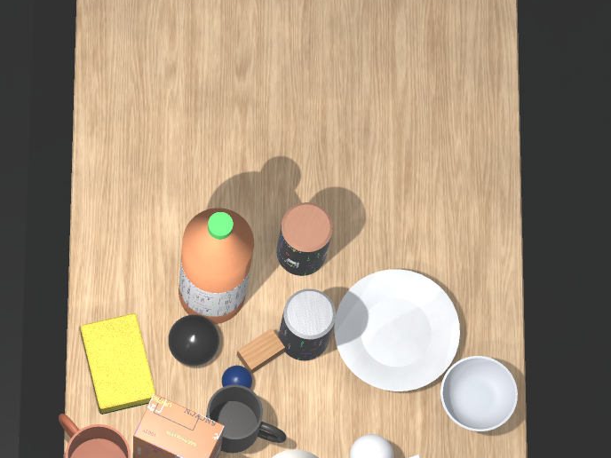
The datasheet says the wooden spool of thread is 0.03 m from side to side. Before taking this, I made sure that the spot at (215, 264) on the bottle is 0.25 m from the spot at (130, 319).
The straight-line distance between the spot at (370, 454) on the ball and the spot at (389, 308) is 0.22 m.
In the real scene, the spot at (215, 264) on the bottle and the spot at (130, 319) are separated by 0.25 m, point to point.
